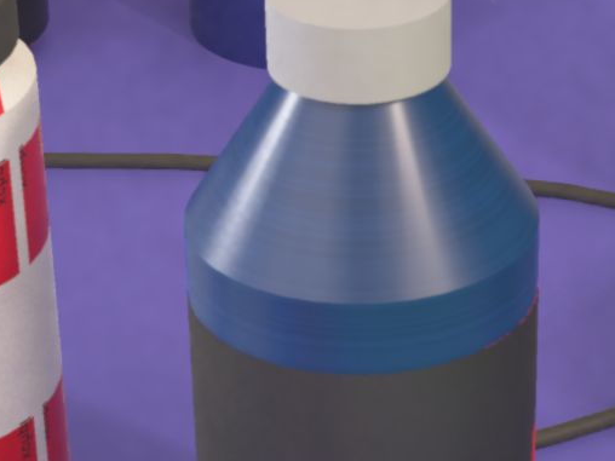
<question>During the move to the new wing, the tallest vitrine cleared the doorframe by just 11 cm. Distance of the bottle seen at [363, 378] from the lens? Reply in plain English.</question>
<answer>Somewhere near 42.1 cm.</answer>
